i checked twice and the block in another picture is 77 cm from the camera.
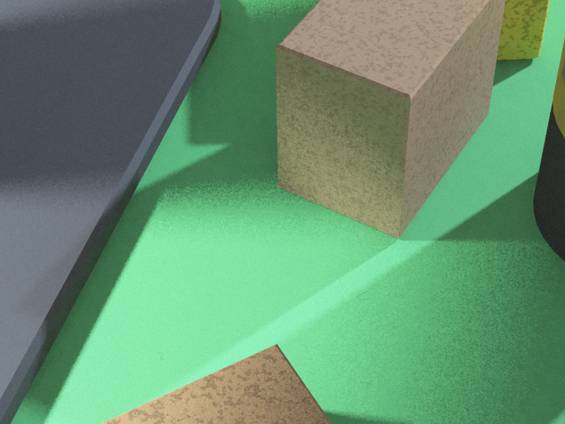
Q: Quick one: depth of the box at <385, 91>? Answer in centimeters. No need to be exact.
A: around 33 cm
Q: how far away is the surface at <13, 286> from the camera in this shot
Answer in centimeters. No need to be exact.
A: around 35 cm
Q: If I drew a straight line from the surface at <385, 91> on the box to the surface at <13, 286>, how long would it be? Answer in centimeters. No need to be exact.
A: around 11 cm
